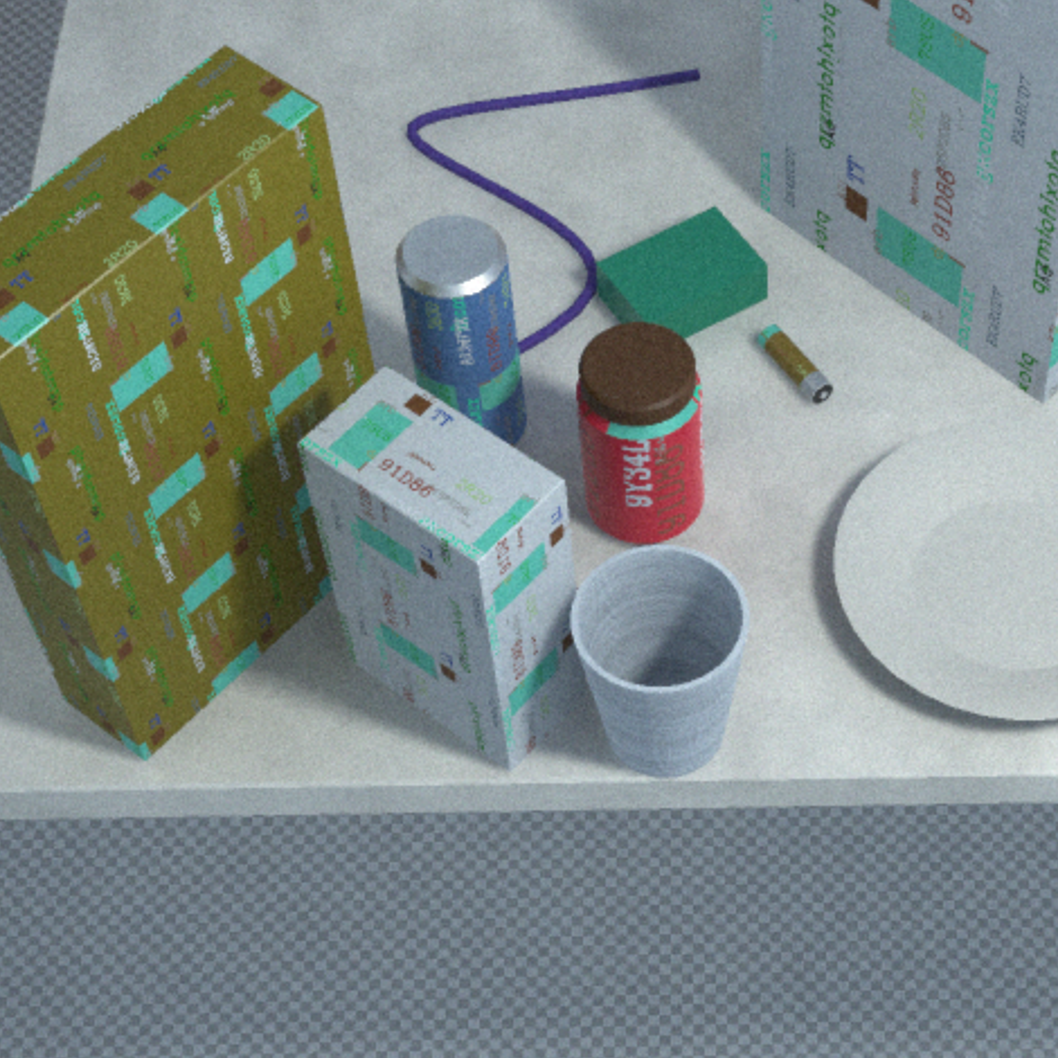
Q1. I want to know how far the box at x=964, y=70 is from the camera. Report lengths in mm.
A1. ~1152 millimeters

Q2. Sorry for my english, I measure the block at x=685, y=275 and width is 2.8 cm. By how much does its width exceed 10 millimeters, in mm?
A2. 18 millimeters

